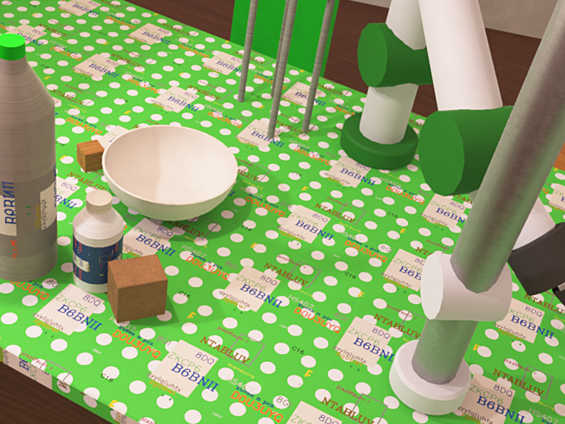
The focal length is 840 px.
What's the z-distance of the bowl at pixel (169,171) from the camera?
That's 125.2 cm.
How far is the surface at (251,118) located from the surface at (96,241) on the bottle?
Just about 49.2 cm.
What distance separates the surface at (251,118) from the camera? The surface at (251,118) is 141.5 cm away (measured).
It's 141.5 cm away.
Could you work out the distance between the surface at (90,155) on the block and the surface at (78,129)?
I get 11.5 cm.
